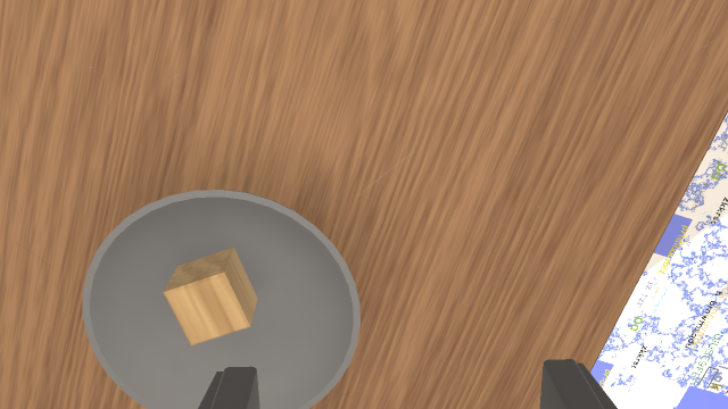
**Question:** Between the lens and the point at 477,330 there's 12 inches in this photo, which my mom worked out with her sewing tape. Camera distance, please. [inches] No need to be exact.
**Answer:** 12 inches.

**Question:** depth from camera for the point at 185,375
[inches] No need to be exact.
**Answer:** 12 inches.

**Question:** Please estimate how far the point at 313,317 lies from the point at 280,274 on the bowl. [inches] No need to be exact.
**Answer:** 1 inch.

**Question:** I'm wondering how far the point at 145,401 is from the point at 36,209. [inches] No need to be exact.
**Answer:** 4 inches.

